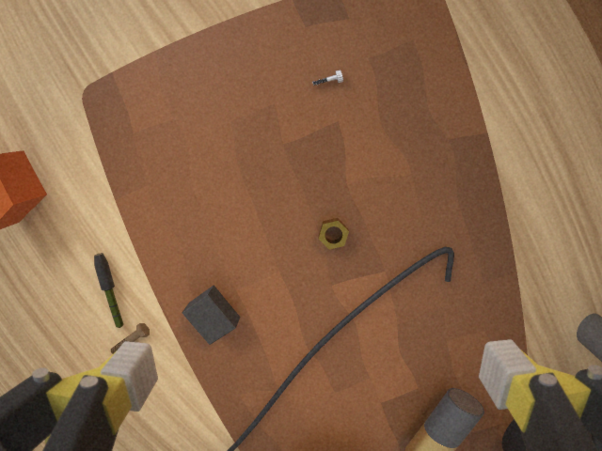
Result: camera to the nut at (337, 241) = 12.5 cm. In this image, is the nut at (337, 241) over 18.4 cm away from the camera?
Nope
